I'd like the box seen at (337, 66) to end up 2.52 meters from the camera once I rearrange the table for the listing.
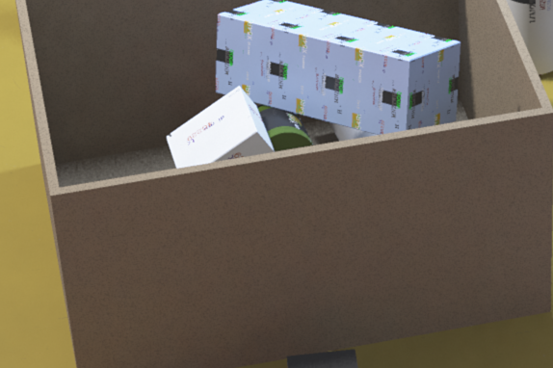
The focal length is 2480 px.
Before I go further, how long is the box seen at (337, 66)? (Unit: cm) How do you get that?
Depth: about 205.9 cm
Edge pixels: (217, 41), (457, 97)
Apparent size = sqrt((457 - 217)^2 + (97 - 41)^2) = 246 px
Actual size = depth * apparent size / focal length = 205.9 * 246 / 2480 = 20.4 cm
